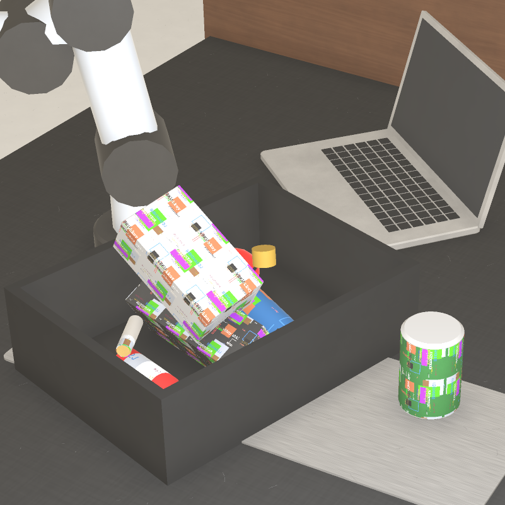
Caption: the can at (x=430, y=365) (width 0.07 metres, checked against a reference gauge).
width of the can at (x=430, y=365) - 0.07 metres
